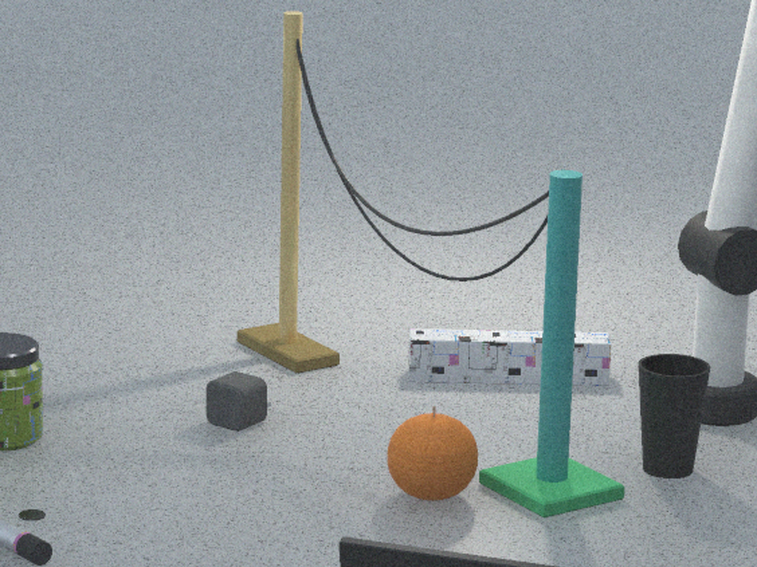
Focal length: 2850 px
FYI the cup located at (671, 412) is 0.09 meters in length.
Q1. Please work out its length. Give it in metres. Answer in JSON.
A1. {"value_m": 0.09}

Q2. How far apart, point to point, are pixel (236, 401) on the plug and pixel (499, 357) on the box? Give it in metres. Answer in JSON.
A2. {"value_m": 0.23}

